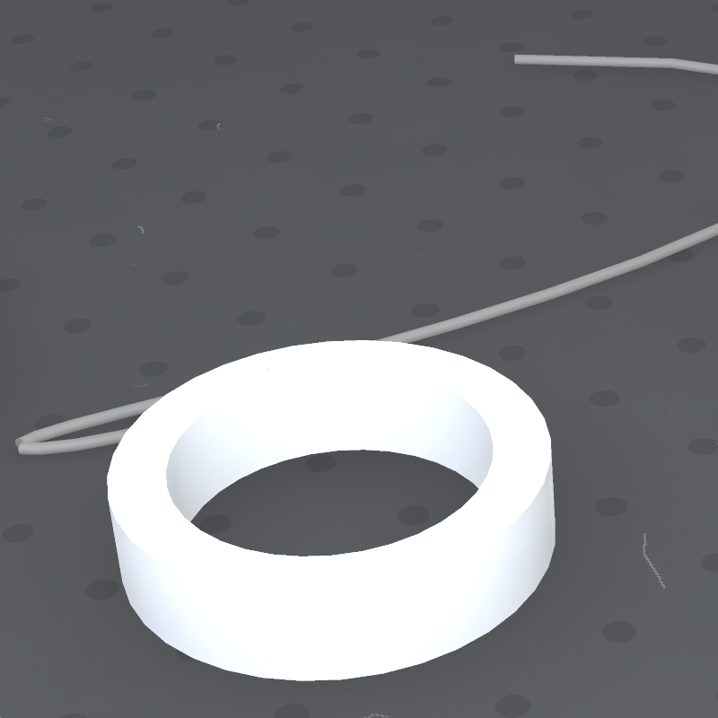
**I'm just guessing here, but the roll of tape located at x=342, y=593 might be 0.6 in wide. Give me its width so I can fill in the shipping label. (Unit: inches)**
3.9 in

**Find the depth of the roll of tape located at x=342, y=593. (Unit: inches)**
20.4 in

